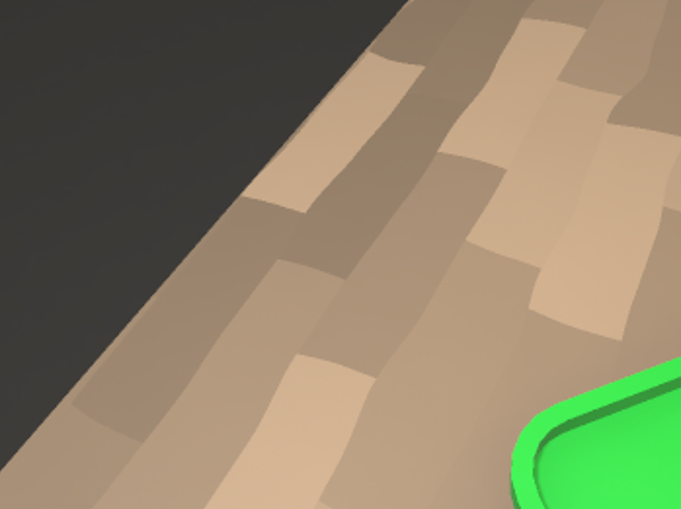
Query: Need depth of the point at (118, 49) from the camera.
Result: Roughly 220.2 cm from the viewpoint.
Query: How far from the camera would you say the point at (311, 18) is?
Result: 213.3 cm.
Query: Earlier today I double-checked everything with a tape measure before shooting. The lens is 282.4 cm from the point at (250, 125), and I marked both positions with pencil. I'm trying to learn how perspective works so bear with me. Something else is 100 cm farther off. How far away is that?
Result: It works out to 382.4 cm.
